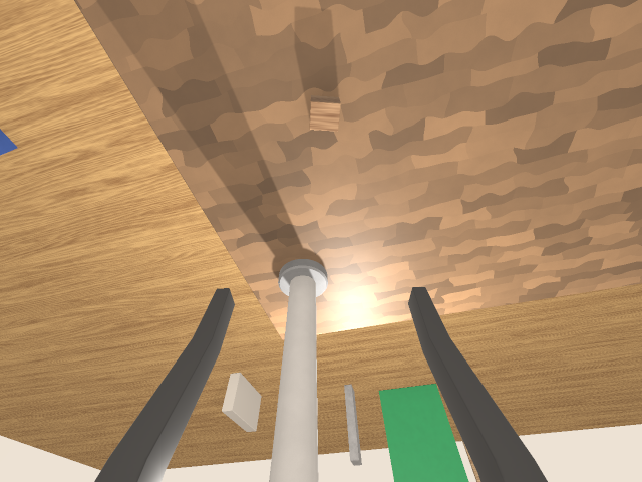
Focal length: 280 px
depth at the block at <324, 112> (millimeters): 306
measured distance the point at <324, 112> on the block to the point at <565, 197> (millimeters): 387
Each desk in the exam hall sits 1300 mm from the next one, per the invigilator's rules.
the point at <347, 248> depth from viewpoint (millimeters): 472
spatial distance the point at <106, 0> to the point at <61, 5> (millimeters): 1000
